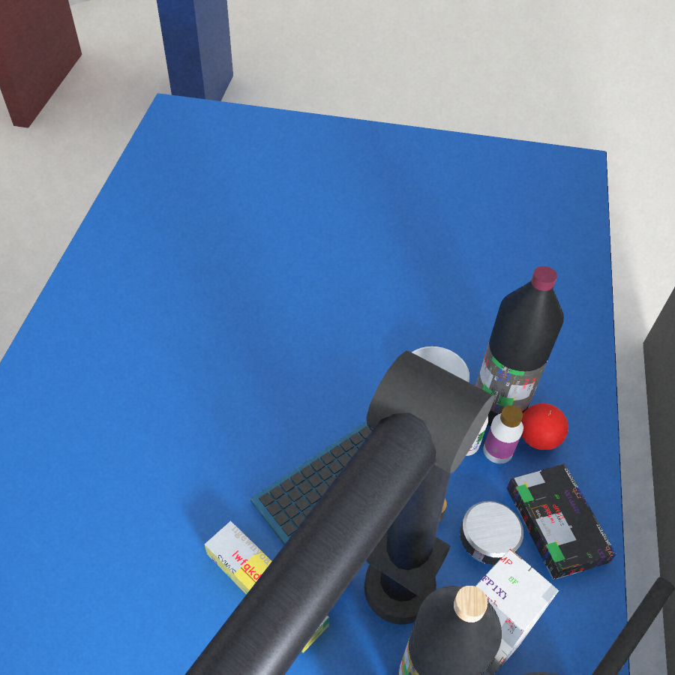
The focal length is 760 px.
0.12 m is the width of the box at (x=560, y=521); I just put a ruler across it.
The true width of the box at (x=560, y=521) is 0.12 m.
